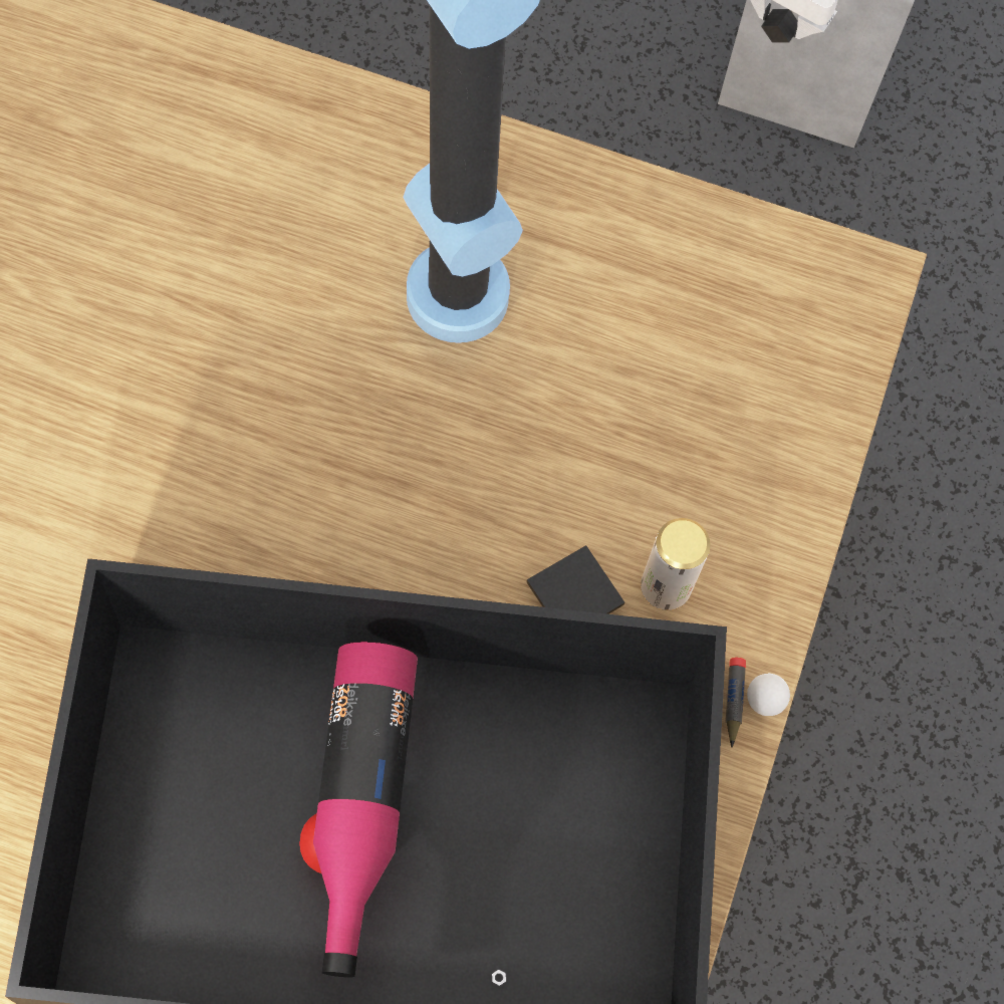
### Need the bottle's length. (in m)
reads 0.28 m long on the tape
0.28 m

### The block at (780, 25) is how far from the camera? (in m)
Approx. 1.77 m

